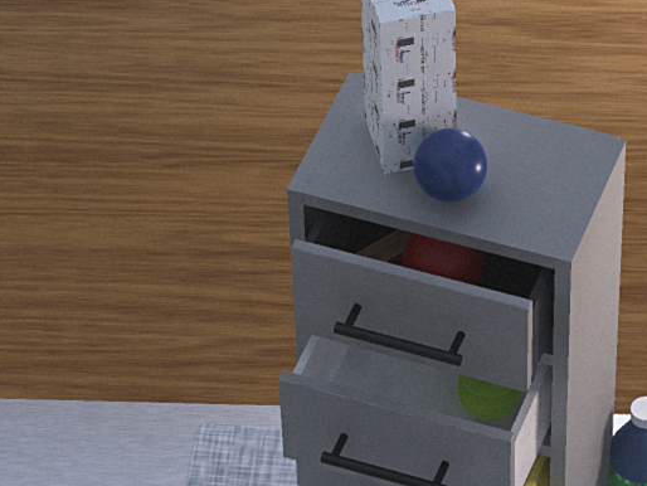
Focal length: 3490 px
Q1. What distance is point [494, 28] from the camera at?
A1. approximately 12.2 ft

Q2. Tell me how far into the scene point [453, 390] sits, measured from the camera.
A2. approximately 10.9 ft

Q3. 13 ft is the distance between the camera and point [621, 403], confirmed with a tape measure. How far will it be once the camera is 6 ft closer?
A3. 7 ft

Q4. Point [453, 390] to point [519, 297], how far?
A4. approximately 0.8 ft

